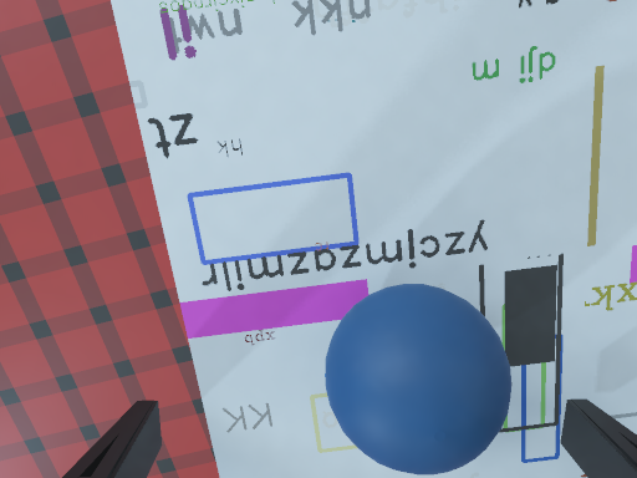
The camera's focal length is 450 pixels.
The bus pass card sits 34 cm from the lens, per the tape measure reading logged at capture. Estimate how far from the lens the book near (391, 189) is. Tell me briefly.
10.8 cm or so.
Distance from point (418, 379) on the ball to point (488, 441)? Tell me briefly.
About 2.1 cm, straight-line.
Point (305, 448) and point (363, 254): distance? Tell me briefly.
~6 cm
